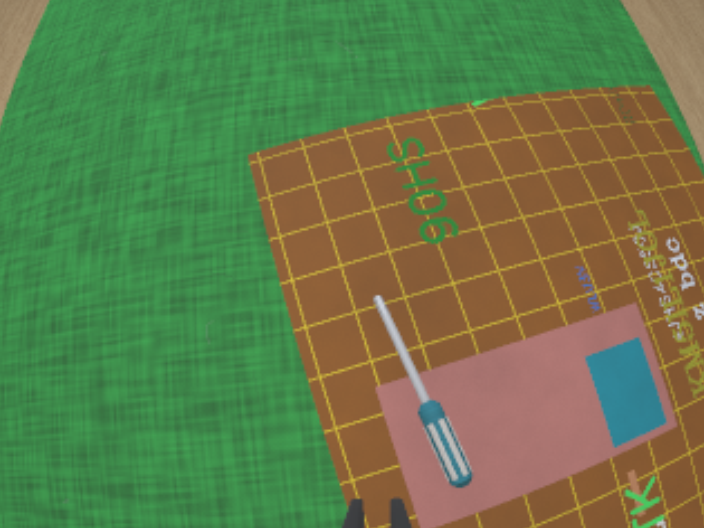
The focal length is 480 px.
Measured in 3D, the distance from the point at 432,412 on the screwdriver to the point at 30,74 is 39.8 cm.
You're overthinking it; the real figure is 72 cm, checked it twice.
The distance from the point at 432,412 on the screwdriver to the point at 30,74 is 72 cm.
